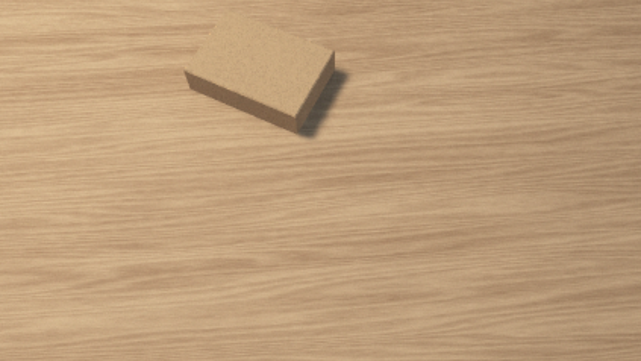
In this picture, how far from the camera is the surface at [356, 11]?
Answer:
Roughly 41.1cm.
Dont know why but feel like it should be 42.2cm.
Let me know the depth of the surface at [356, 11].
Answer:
Maybe 41.1cm.
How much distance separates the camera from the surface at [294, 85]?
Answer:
Maybe 35.9cm.
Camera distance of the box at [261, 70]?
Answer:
Looks like 36.4cm.
